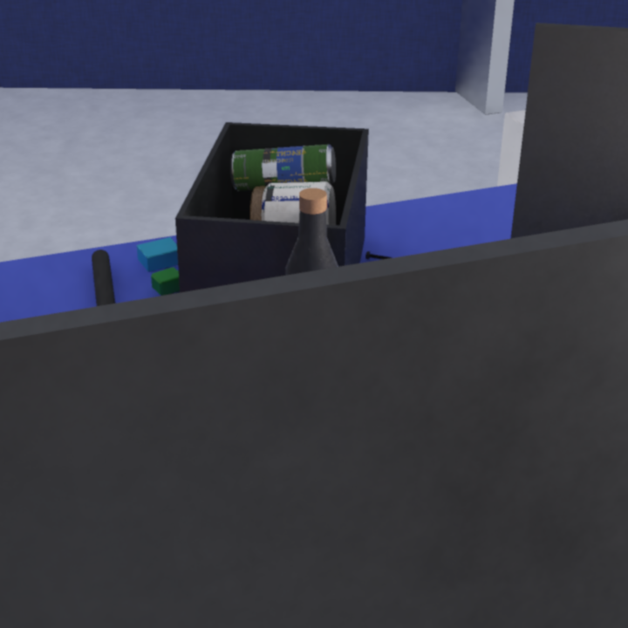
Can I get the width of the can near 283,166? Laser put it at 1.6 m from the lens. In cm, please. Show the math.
Distance from the camera = 160.0 cm (given)
Edges: (281, 147), (284, 182)
Size in pixels = √((284 − 281)² + (182 − 147)²) = 35 px
Focal length ≈ 1090 px
True size = distance from the camera × size in pixels ÷ focal length = 160.0 × 35 ÷ 1090 = 5.1 cm
